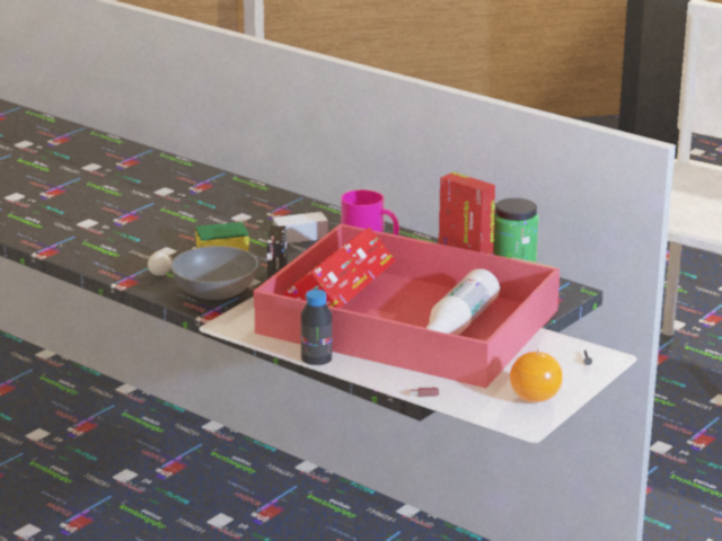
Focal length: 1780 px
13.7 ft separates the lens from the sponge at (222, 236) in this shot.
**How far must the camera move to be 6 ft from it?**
7.7 ft

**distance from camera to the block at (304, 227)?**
13.9 ft

